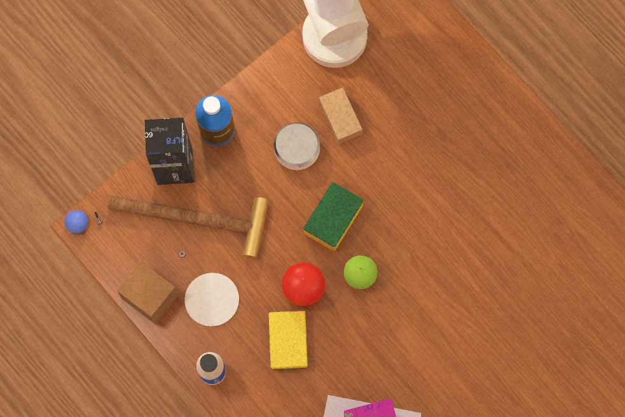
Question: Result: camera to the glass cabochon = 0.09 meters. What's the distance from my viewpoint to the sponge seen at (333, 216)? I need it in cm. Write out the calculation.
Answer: Physical size: about 7.0 cm
Edge pixels: (317, 206), (349, 226)
Size in the image = sqrt((349 - 317)^2 + (226 - 206)^2) = 38 px
Focal length: about 1790 px
Depth = focal length * physical size / size in the image = 1790 * 7.0 / 38 = 329.7 cm
